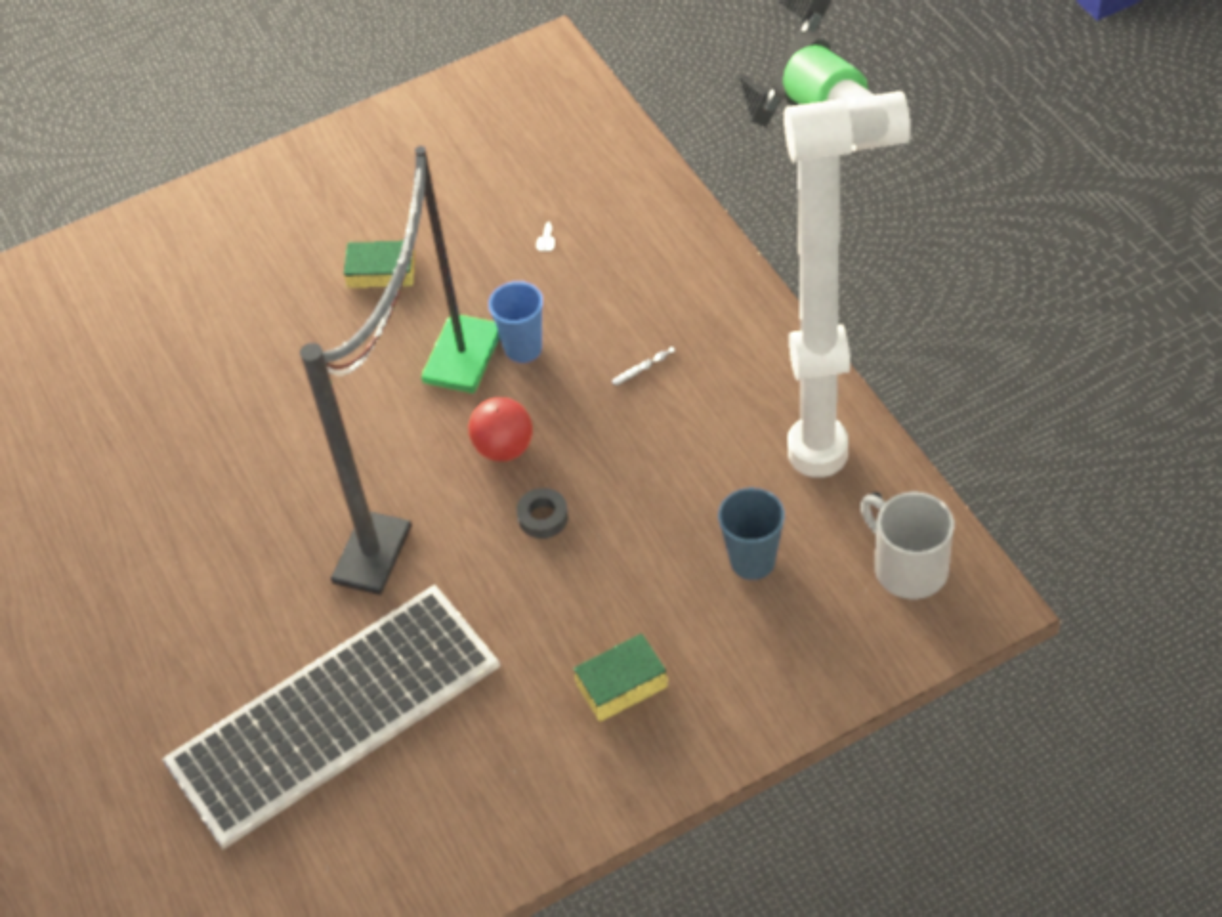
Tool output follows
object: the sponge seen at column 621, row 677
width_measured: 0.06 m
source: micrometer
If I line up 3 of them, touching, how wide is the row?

0.18 m.

